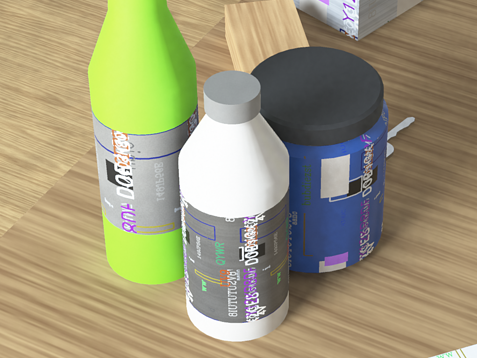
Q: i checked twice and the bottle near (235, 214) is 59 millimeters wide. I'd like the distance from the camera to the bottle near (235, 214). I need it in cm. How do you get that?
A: True span ≈ 5.9 cm (as stated)
Endpoints: (181, 205), (288, 205)
Span in the image = 288 - 181 = 107 px
Focal length ≈ 1540 px
Distance from the camera = focal length · true span / span in the image = 1540 · 5.9 / 107 = 84.9 cm
